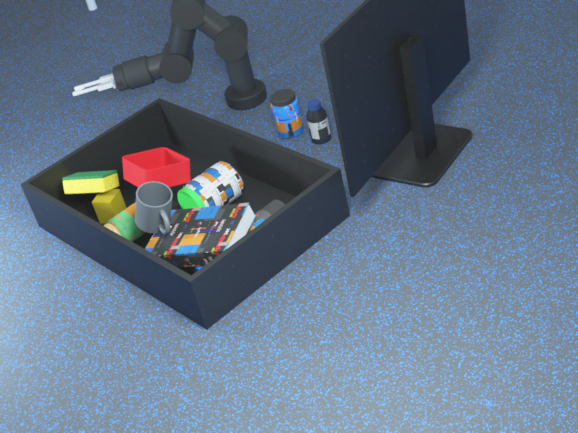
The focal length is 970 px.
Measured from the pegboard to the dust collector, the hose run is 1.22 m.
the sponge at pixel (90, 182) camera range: 2.11 m
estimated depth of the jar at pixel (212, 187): 2.04 m
